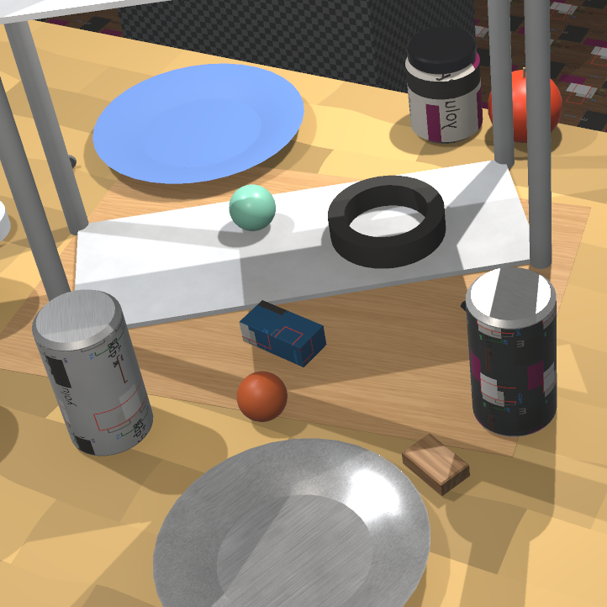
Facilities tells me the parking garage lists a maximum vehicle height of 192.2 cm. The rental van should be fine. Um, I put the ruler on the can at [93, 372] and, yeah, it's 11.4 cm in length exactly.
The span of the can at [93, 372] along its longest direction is 11.4 cm.
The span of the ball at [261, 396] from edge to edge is 3.4 cm.
